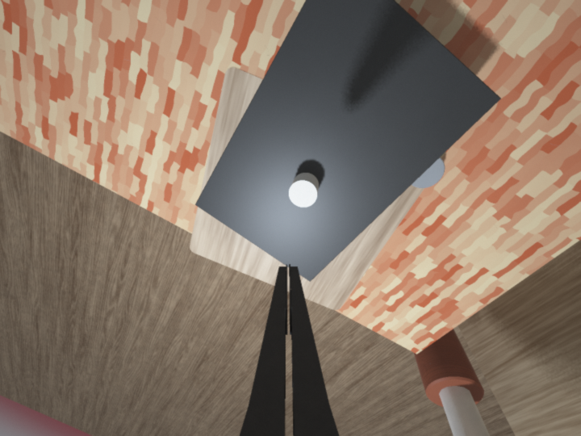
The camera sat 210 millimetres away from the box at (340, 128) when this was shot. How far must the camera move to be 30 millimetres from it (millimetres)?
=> 180 millimetres
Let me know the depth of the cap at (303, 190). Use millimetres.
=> approximately 215 millimetres
